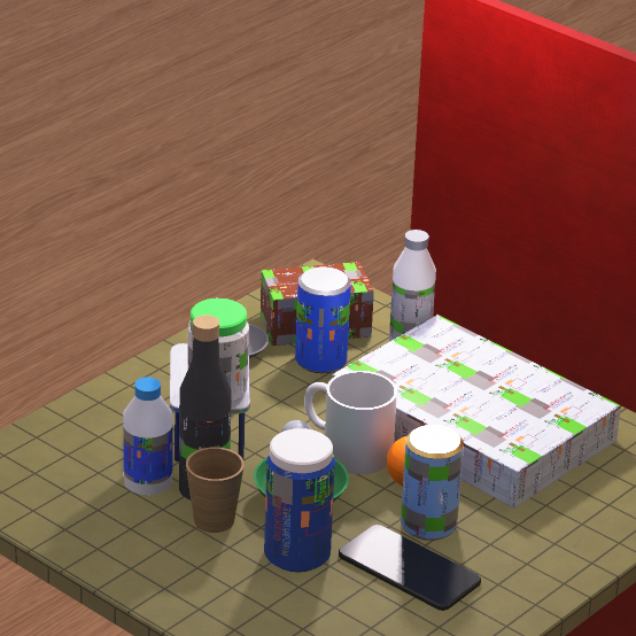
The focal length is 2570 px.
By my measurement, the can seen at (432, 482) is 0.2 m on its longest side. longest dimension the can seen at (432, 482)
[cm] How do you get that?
Actual size ≈ 20.0 cm (from the question)
So the length is 20.0 cm.
